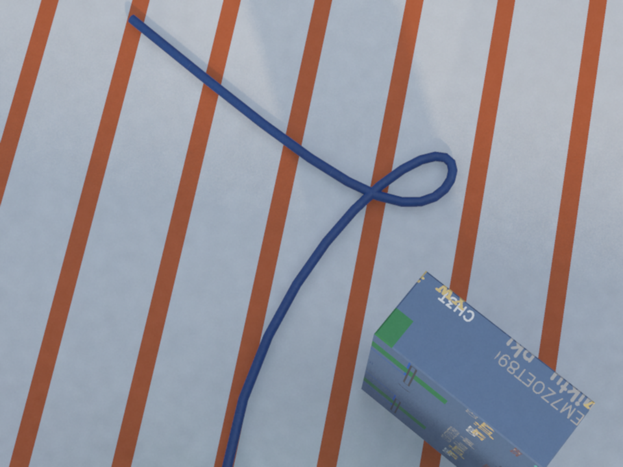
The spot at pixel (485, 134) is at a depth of 28.7 in.
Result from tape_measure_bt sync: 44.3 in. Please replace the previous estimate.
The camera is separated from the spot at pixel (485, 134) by 44.3 in.
